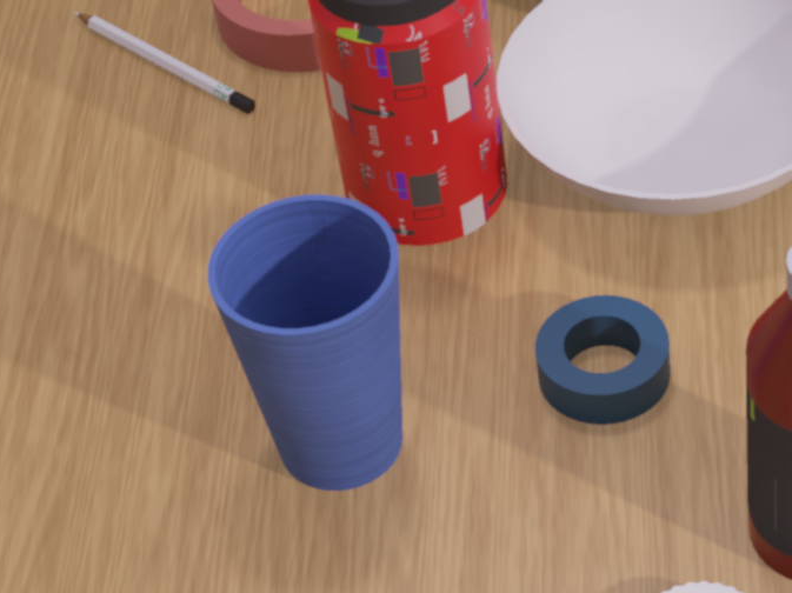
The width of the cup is 65 mm.
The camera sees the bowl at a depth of 1085 mm.
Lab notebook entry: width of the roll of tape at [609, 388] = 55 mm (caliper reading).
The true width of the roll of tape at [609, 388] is 55 mm.
